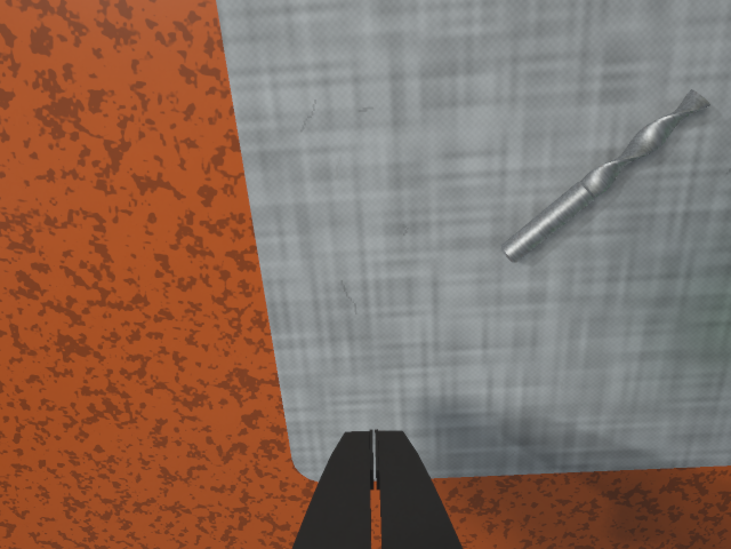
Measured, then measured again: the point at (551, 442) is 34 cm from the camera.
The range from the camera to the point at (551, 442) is 34 cm.
